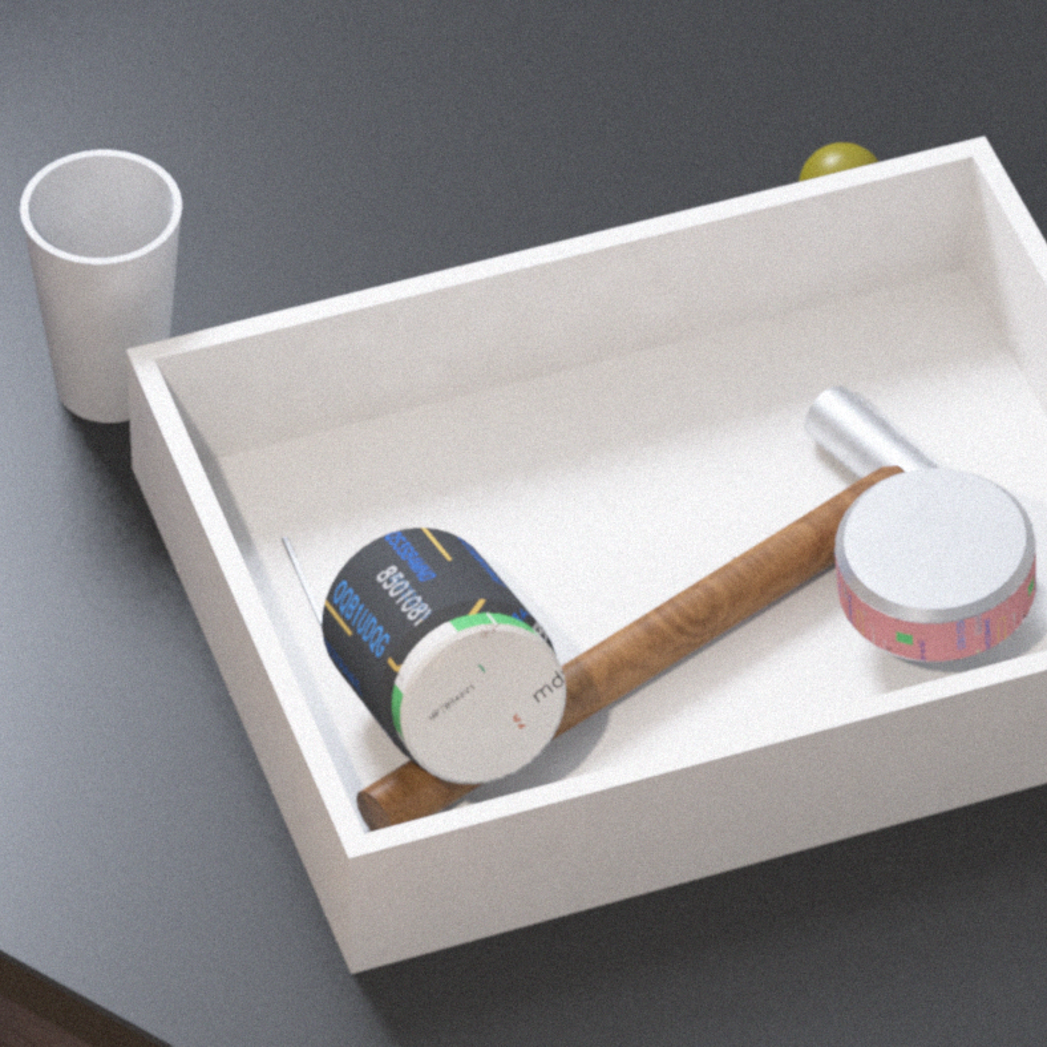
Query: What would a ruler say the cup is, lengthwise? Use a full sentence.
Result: The true length of the cup, not its pixel size, is 0.12m.
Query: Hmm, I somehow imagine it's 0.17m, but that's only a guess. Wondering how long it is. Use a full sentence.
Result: Along its longest axis, the cup measures 0.12m.
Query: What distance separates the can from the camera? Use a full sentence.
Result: Measured from the camera, the can is 2.79m away.
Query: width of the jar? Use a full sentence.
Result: The width across the jar works out to 0.08m.
